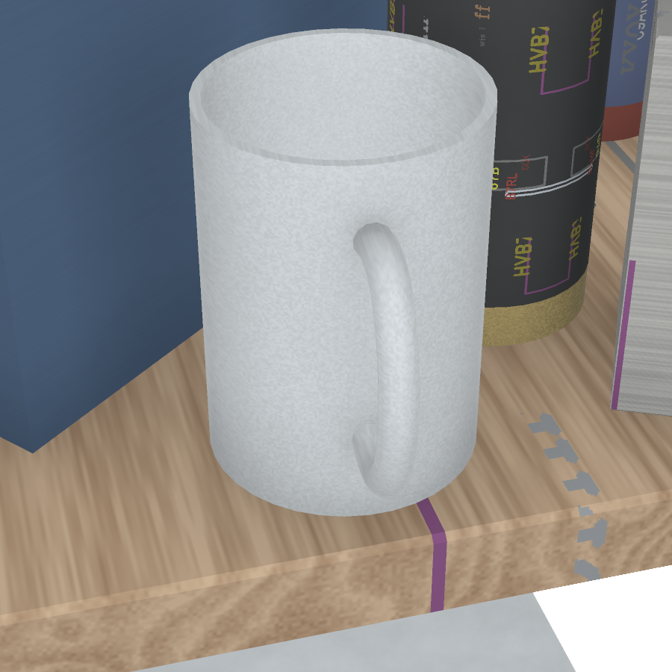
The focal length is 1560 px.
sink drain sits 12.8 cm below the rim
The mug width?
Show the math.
Distance from the camera ≈ 41.7 cm
Opposite edges: (199, 272), (486, 272)
Span in the image = 486 - 199 = 287 px
Actual span = distance from the camera * span in the image / focal length = 41.7 * 287 / 1560 = 7.7 cm
